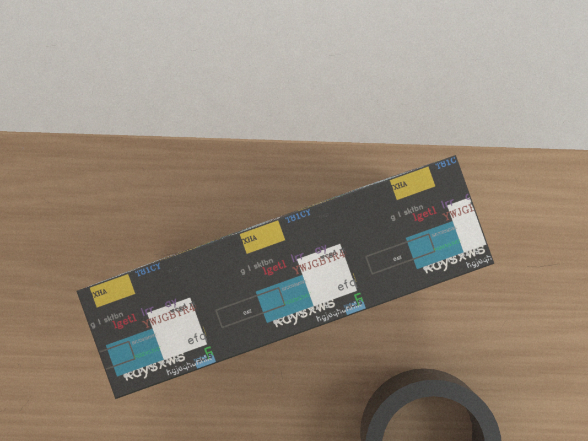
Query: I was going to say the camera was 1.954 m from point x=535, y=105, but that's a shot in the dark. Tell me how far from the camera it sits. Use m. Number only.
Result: 1.438
